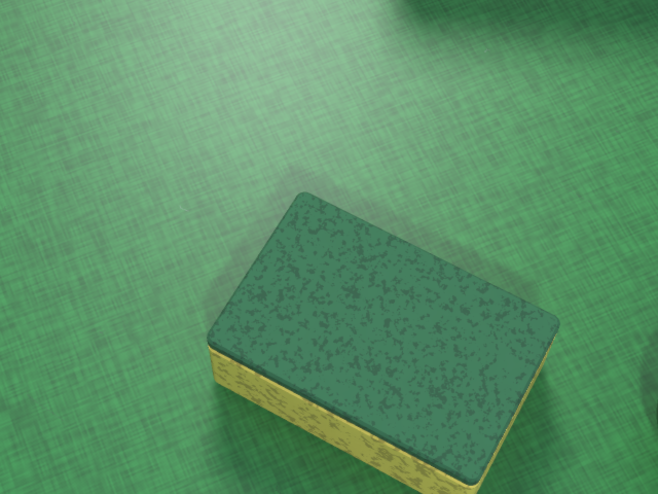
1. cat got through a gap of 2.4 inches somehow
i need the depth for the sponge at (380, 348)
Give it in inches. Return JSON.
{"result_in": 18.6}
